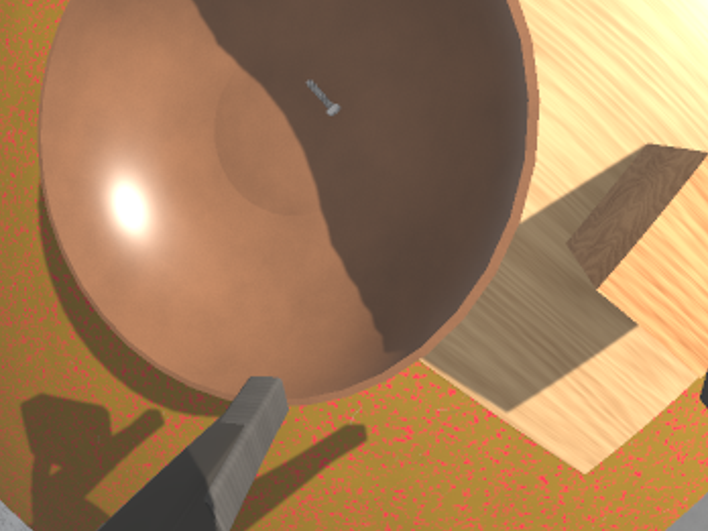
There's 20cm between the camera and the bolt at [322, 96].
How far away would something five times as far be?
100cm.

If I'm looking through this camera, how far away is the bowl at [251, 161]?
Around 22.4cm.

